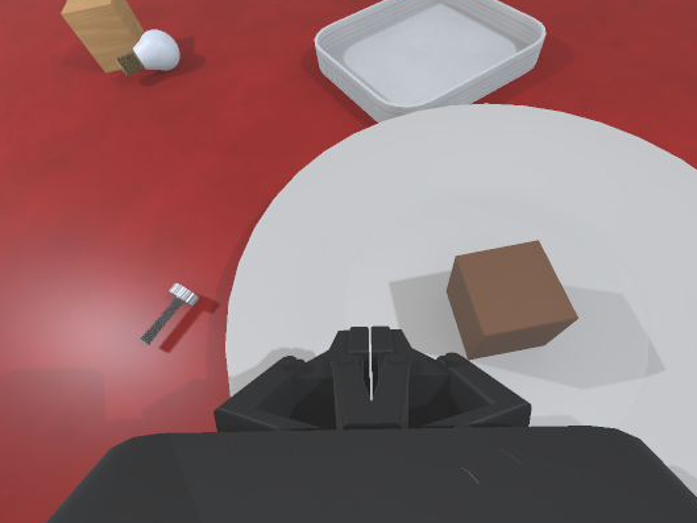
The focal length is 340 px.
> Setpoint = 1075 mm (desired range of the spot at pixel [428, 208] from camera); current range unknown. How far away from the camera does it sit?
203 mm
